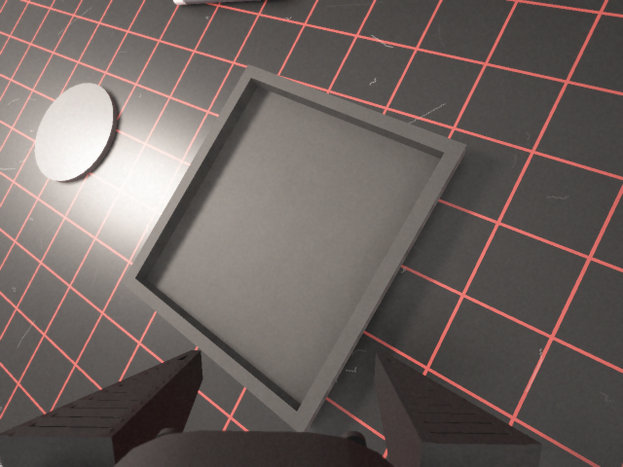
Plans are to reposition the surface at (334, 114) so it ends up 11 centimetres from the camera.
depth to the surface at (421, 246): 18 centimetres
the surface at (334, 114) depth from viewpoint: 20 centimetres
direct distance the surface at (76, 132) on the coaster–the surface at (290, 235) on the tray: 21 centimetres
